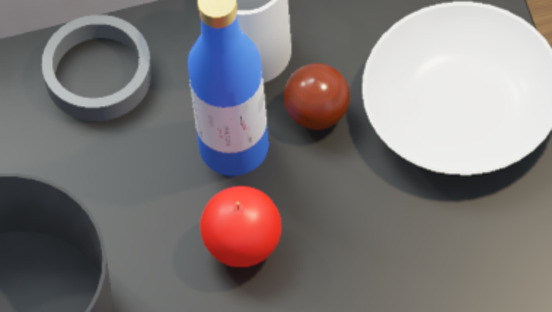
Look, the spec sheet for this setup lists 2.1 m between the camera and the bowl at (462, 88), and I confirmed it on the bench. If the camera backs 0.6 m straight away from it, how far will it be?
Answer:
2.7 m
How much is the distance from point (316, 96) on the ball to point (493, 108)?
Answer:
roughly 0.13 m
